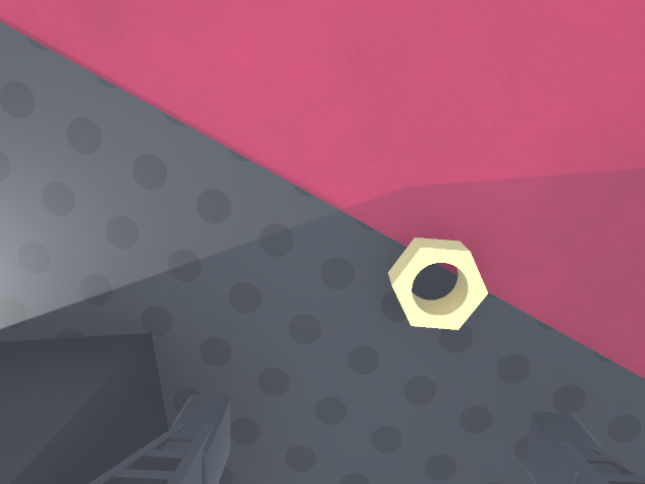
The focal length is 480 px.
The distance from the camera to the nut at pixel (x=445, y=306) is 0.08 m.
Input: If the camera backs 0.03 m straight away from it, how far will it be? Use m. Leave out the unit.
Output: 0.11
